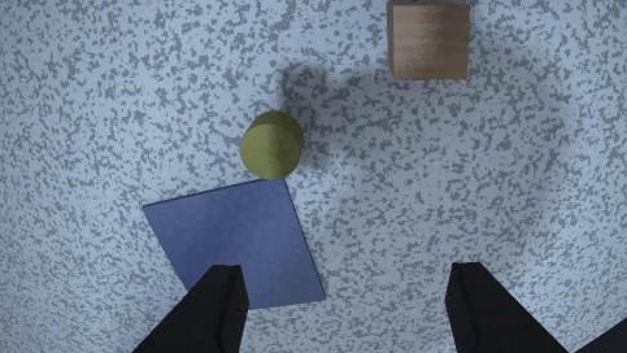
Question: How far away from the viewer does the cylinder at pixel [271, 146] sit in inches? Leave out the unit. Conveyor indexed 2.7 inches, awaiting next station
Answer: 7.9

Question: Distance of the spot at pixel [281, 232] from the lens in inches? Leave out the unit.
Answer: 9.7

